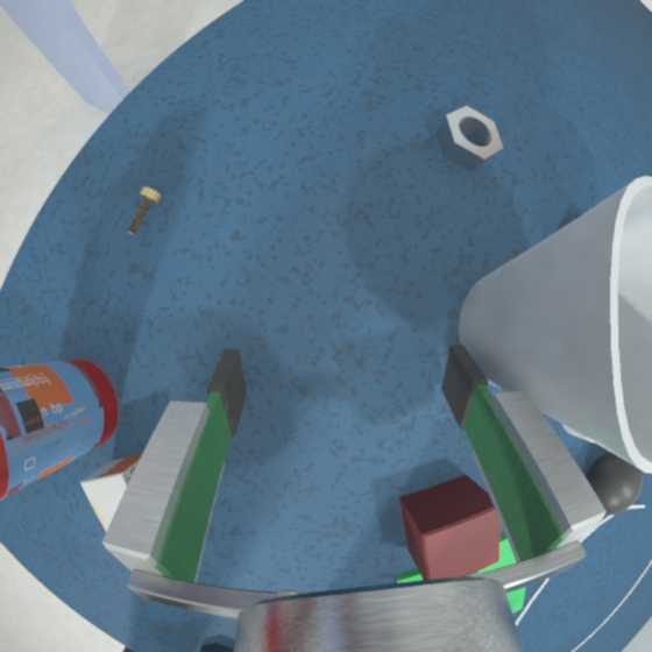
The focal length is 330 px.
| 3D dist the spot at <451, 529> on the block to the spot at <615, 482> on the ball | 4.9 inches. |
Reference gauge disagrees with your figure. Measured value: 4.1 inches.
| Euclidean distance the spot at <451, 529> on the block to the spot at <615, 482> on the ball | 4.1 inches. |
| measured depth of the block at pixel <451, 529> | 3.8 inches. |
